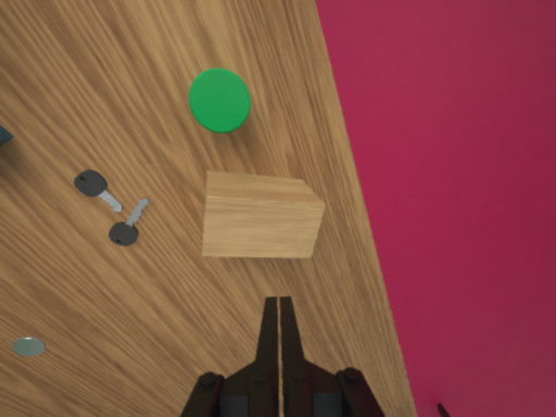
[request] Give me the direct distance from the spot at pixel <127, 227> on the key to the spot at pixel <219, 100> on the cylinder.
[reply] Around 13.4 cm
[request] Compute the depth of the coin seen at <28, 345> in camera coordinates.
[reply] Around 25.1 cm
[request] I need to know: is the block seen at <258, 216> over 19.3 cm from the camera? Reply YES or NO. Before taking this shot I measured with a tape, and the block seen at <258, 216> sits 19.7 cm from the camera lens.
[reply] YES
